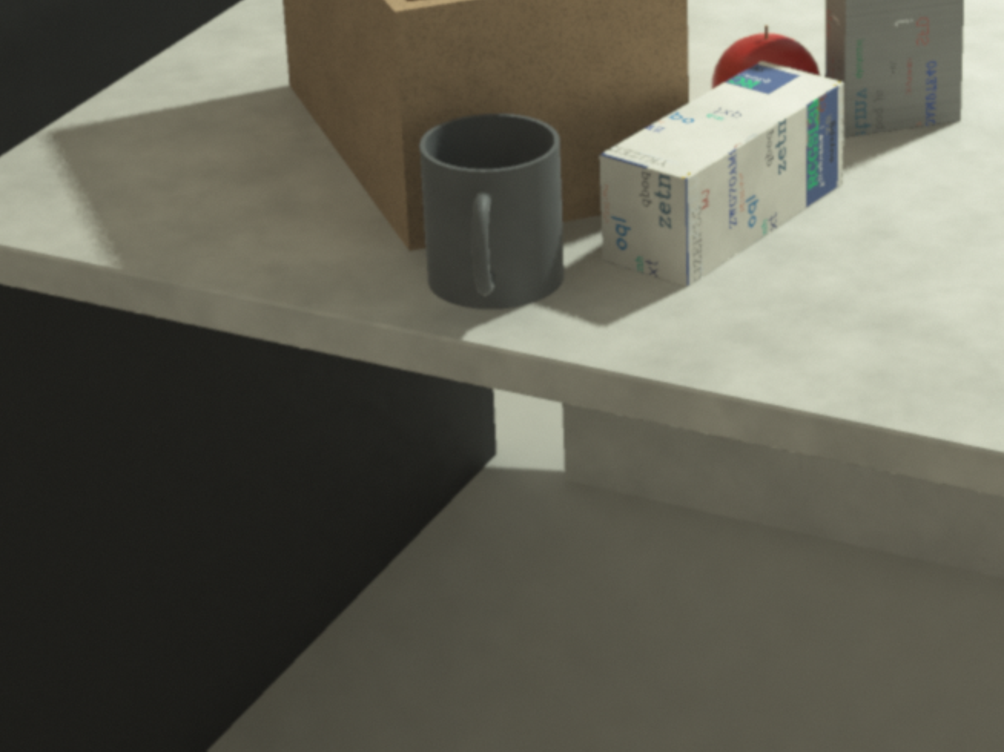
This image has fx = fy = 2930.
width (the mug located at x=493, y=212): 0.09 m
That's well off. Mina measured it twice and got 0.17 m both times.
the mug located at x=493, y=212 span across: 0.17 m
